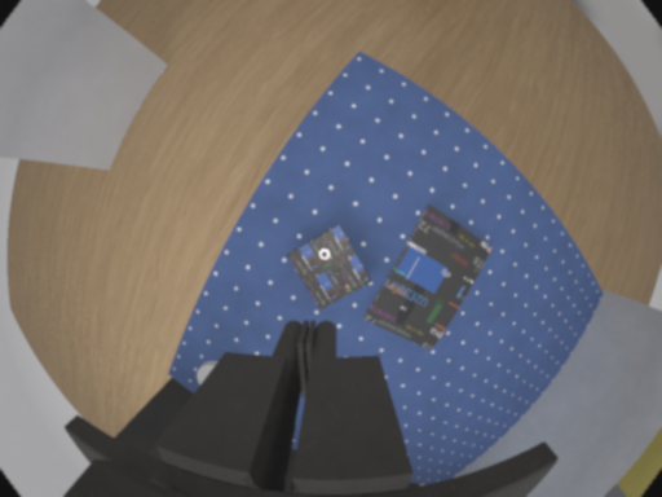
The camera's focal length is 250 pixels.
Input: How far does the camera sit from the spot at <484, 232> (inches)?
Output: 14.4
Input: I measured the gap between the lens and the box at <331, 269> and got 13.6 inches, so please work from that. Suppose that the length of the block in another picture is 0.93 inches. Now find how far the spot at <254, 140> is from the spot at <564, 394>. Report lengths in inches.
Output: 65.7
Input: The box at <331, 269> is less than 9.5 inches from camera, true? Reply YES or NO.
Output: NO
